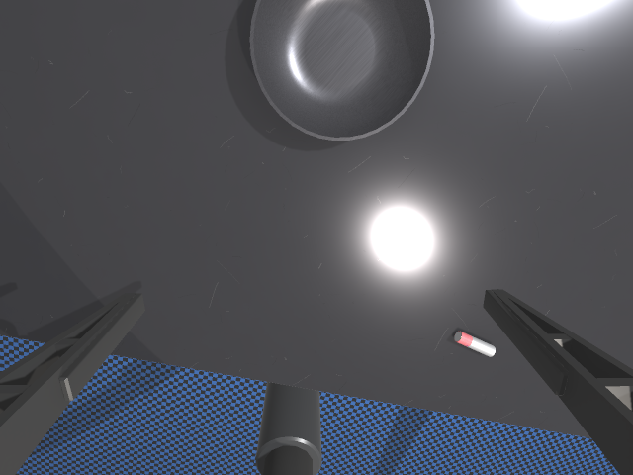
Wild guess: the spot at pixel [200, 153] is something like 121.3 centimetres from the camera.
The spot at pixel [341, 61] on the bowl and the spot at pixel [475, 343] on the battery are 35.3 centimetres apart.
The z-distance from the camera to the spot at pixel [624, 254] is 44.2 centimetres.
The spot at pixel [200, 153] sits 39.5 centimetres from the camera.
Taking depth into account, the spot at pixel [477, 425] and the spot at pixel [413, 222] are 142.5 centimetres apart.
